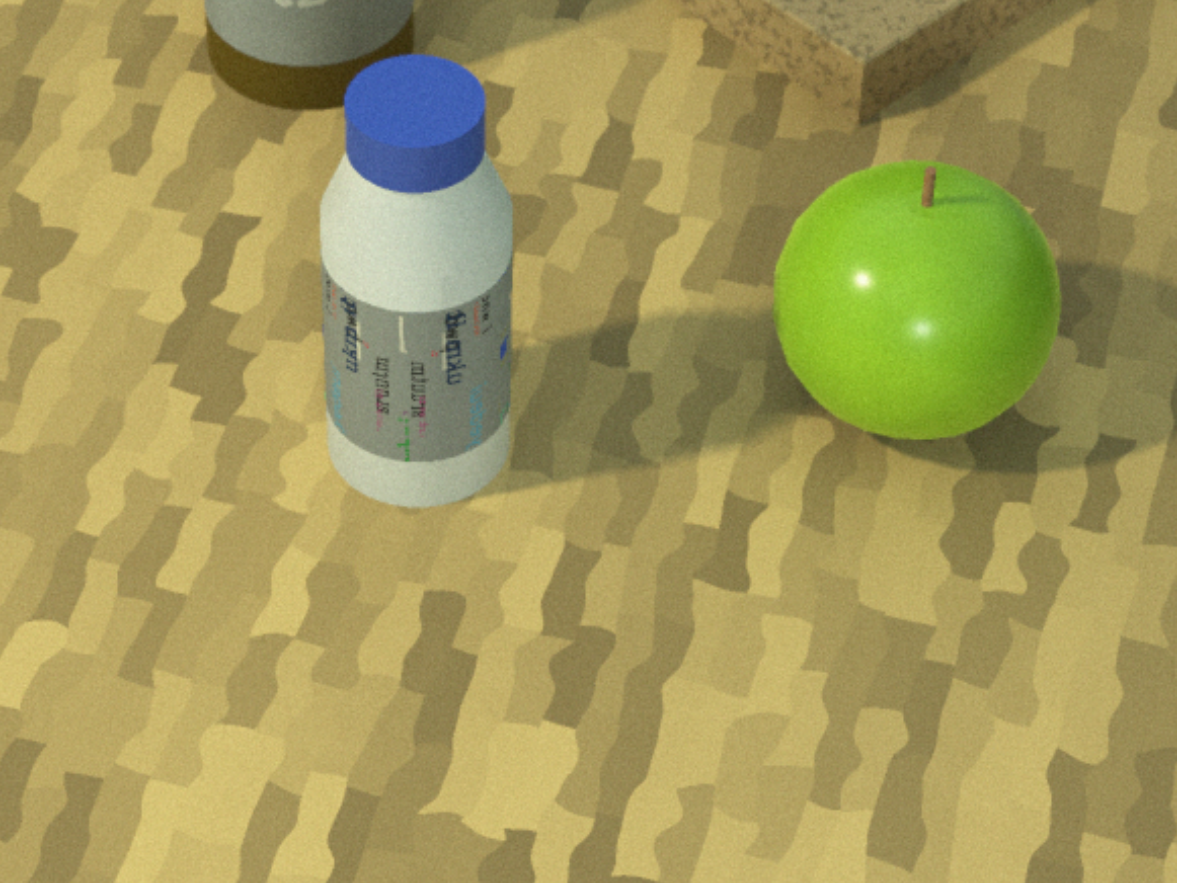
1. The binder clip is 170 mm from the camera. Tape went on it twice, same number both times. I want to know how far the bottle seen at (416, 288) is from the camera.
Maybe 806 mm.
